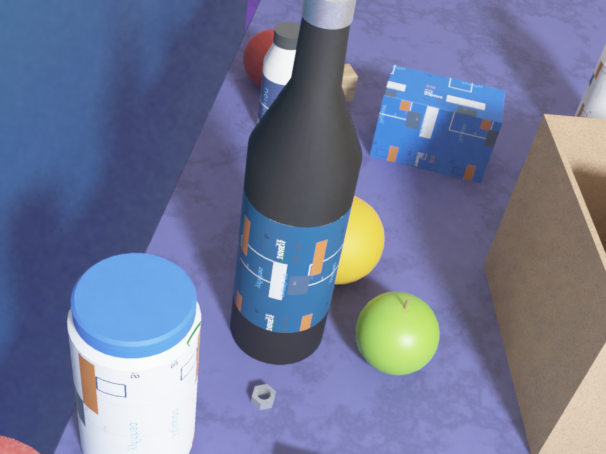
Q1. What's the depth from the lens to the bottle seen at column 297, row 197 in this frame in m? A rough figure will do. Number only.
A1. 0.52

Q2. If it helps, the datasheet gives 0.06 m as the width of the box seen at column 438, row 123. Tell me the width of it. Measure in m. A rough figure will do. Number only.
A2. 0.06

